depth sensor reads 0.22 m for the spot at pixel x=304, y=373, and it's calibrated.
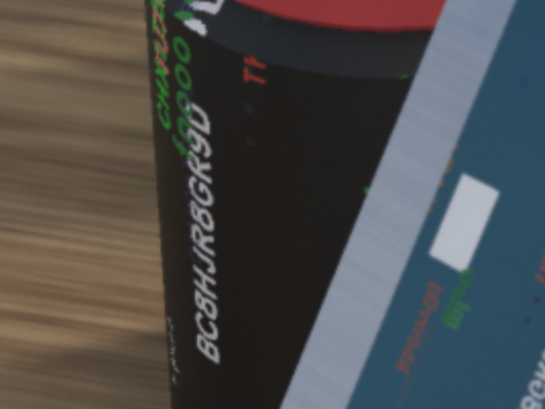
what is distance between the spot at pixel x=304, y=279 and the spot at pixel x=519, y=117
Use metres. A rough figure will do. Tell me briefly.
Straight line: 0.1 m.

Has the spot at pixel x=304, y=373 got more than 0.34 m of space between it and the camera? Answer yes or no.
No.

